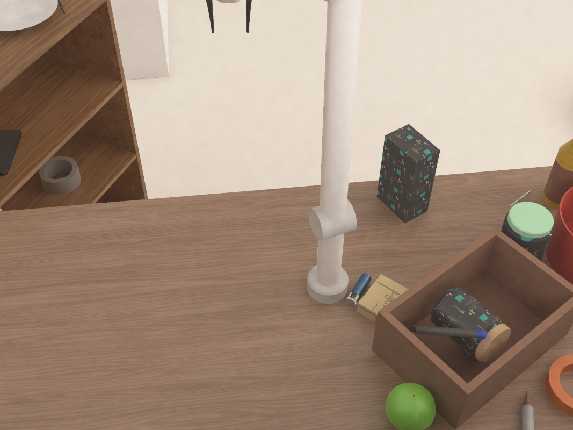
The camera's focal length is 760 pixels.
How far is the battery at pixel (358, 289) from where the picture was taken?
About 1.43 m.
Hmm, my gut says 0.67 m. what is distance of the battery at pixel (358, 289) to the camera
About 1.43 m.
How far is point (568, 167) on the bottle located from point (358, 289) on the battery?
About 0.49 m.
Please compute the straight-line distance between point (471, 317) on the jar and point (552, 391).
About 0.19 m.
